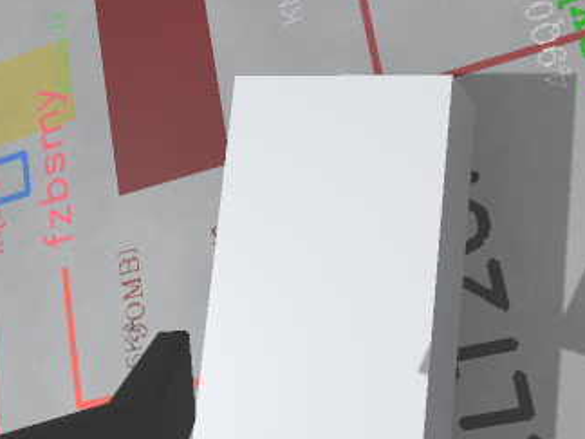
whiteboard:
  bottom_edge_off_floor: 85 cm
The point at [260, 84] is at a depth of 17.3 cm.
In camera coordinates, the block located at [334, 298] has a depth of 16 cm.
